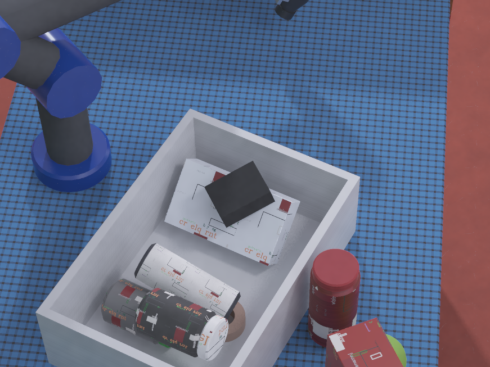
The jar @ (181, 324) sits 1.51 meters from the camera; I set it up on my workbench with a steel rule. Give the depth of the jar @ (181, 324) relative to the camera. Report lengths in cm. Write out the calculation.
Distance = 151.0 cm (as stated)
No estimate is needed, so the answer is 151.0 cm.
